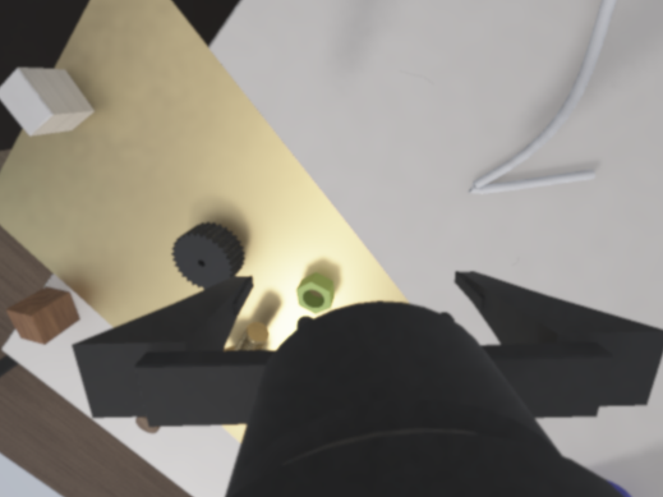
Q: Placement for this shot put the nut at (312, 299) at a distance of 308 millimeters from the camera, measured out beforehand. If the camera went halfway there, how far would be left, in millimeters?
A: 154 millimeters
